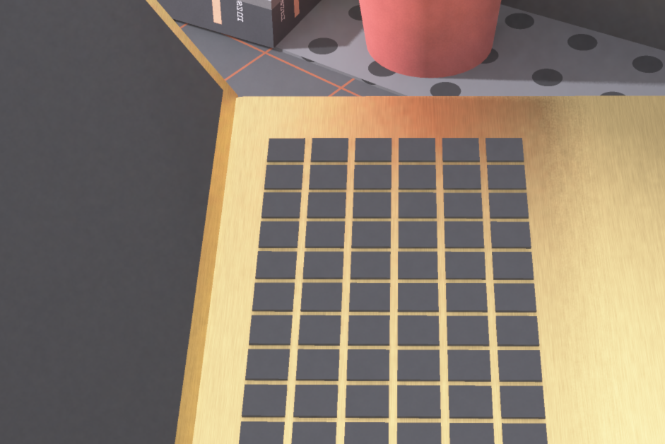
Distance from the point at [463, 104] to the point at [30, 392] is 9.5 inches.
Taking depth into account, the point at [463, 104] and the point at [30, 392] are 9.5 inches apart.
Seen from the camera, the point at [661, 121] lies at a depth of 24.8 inches.
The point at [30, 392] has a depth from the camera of 17.9 inches.
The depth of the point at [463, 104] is 25.2 inches.
